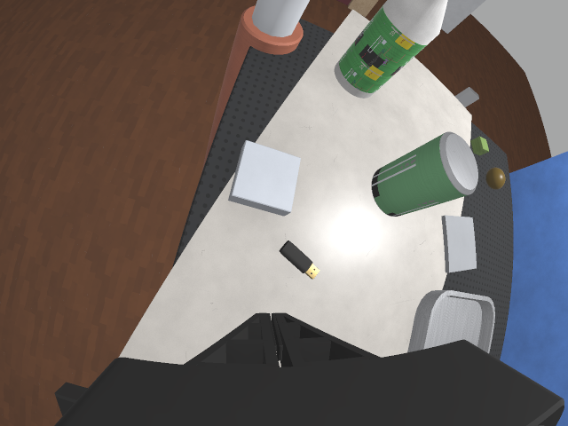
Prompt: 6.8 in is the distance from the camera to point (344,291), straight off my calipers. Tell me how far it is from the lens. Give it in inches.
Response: 6.8 in.

